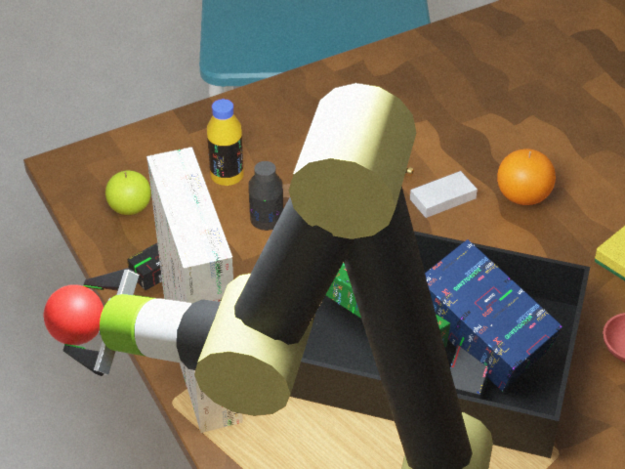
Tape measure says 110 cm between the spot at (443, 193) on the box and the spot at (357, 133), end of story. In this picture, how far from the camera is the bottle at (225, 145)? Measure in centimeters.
It's 252.1 cm away.

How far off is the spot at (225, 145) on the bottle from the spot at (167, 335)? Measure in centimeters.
89 cm

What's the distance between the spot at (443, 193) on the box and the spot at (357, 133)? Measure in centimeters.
110 cm

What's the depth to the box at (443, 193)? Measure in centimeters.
253.8 cm.

